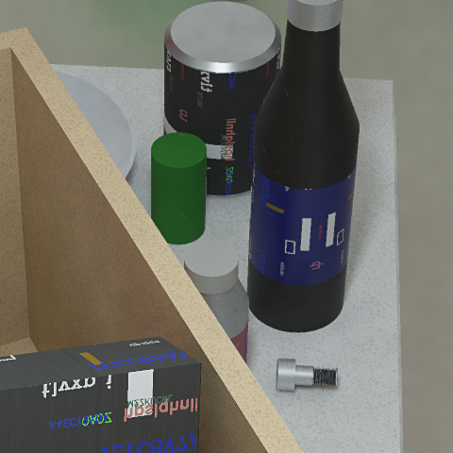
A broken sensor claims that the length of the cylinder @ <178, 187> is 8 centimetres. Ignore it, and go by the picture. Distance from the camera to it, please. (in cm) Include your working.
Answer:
Actual size ≈ 7.2 cm
Endpoints: (178, 132), (178, 243)
Size in the image = 243 - 132 = 111 px
Focal length ≈ 1860 px
Distance = focal length · actual size / size in the image = 1860 · 7.2 / 111 = 120.6 cm
